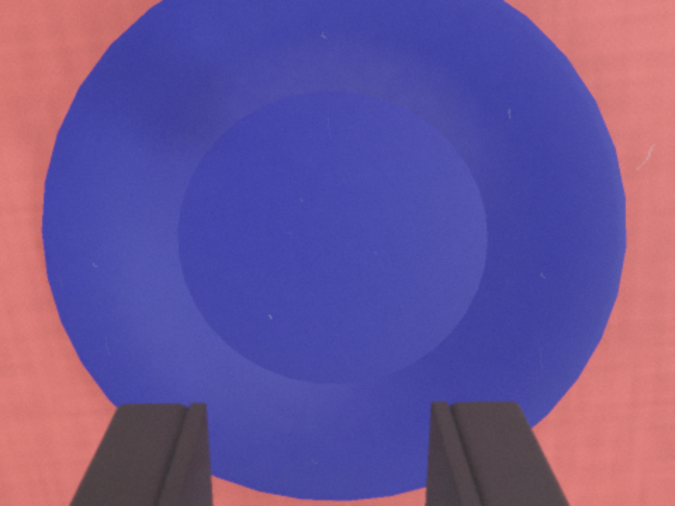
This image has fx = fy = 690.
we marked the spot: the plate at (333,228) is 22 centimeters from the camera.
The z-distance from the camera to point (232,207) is 21.8 centimeters.
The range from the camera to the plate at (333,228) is 22 centimeters.
